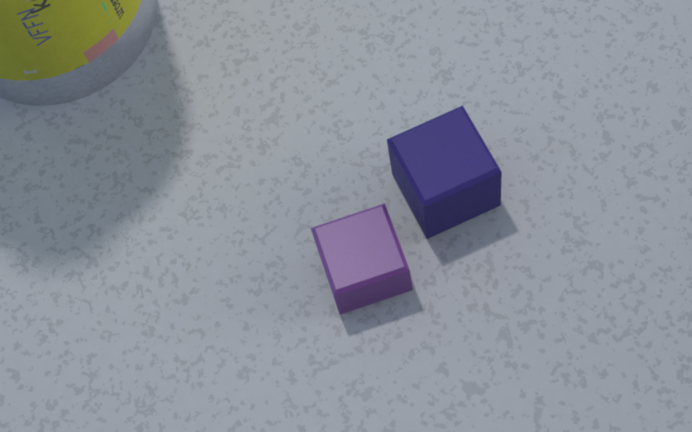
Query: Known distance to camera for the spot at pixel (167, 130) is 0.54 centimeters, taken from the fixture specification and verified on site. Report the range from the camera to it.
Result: Roughly 35.7 centimeters. The 0.54 centimeters figure must have the wrong number or unit.
